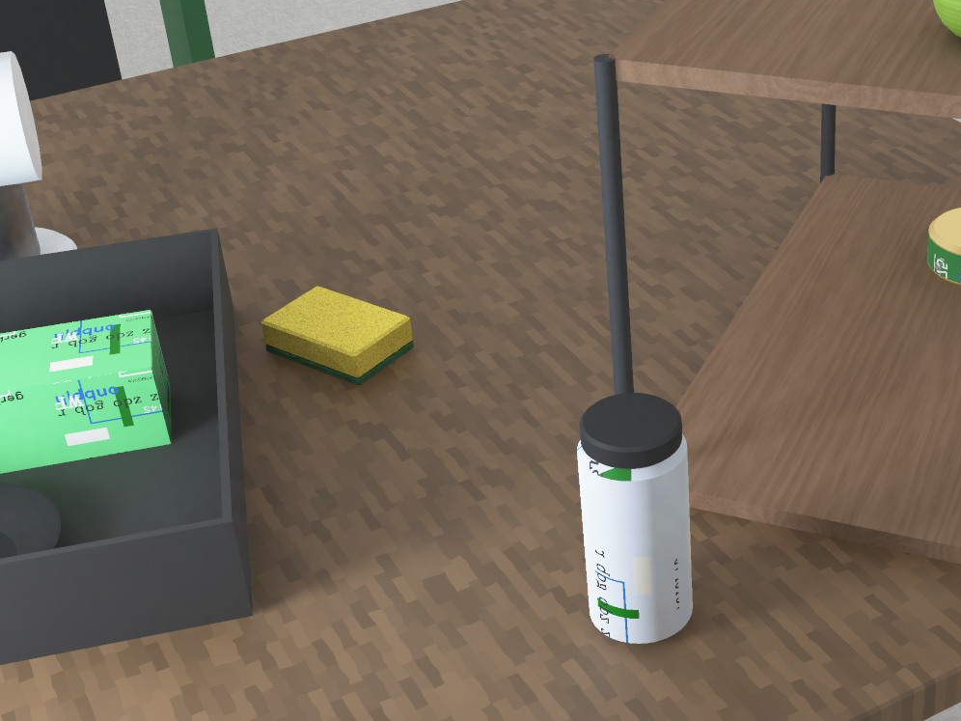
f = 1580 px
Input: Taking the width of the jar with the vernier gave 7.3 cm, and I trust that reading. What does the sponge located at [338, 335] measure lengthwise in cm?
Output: 13
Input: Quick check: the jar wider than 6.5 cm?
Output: yes
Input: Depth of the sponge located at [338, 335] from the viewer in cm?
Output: 145.2
